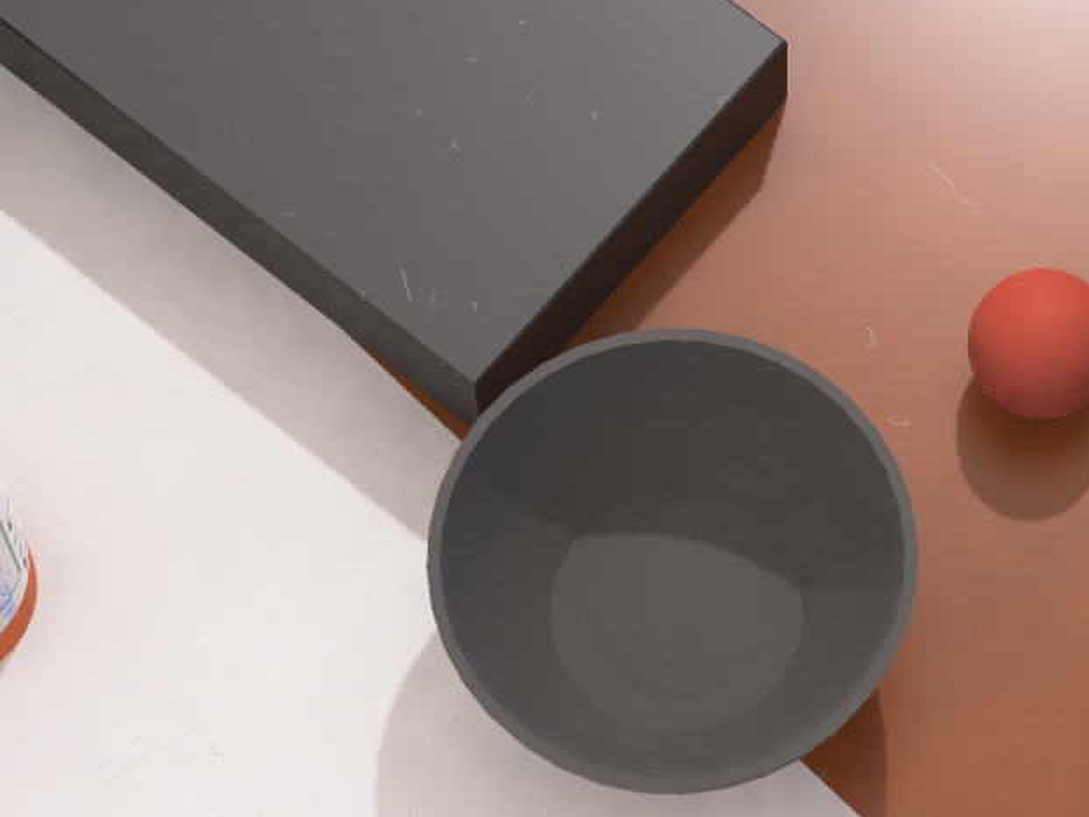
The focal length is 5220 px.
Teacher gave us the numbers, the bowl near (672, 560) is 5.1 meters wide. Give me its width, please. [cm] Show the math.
5.1 meters can't be right, so I'll go by the picture.
Depth ≈ 118.2 cm
Edges: (504, 728), (840, 392)
Size in the image = √((840 - 504)² + (728 - 392)²) = 475 px
Real size = depth × size in the image / focal length = 118.2 × 475 / 5220 = 10.8 cm
